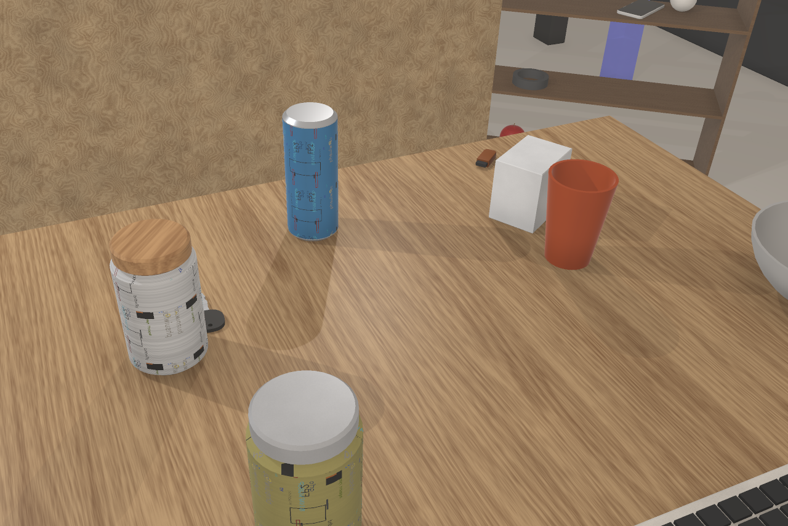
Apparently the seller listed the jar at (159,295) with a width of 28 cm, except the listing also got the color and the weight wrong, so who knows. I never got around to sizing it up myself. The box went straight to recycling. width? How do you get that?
Depth ≈ 60.6 cm
Opposite edges: (118, 305), (200, 288)
Size in pixels = √((200 - 118)² + (305 - 288)²) = 84 px
Focal length ≈ 780 px
Actual size = depth · size in pixels / focal length = 60.6 · 84 / 780 = 6.5 cm
